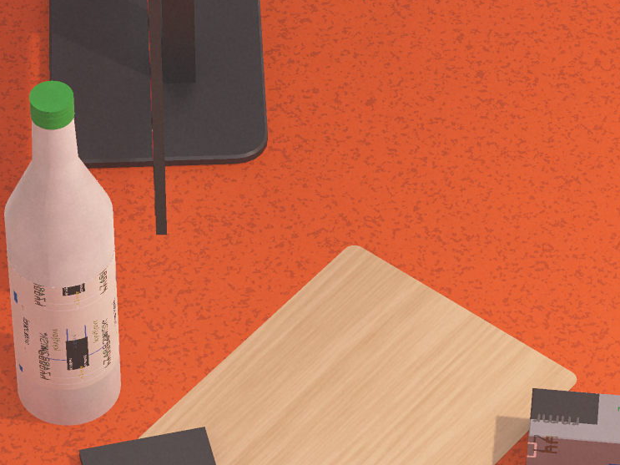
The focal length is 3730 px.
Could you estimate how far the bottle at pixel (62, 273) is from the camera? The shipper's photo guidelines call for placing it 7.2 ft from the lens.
Around 8.5 ft.
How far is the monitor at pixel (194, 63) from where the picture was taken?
Around 9.6 ft.
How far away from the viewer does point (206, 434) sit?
Around 8.9 ft.
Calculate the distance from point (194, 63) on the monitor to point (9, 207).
Around 1.2 ft.
